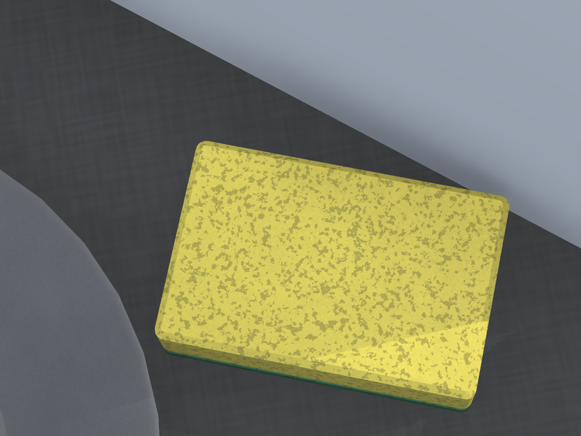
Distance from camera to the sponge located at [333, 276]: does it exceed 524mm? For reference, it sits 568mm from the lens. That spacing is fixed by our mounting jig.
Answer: Yep
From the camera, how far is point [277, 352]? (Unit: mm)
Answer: That's 562mm.
